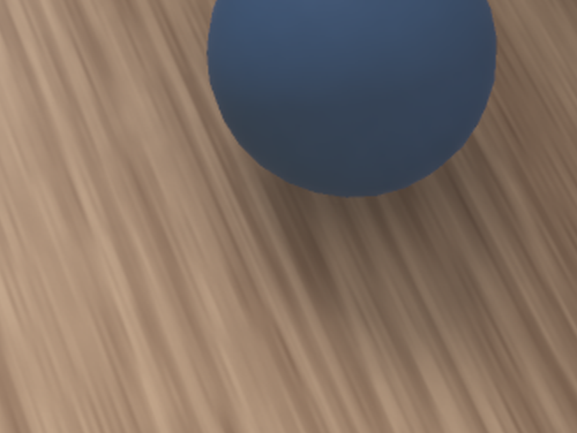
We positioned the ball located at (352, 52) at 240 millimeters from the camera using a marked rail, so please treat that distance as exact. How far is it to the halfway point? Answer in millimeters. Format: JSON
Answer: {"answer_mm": 120}
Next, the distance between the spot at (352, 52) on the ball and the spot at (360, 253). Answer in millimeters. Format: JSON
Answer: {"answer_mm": 55}
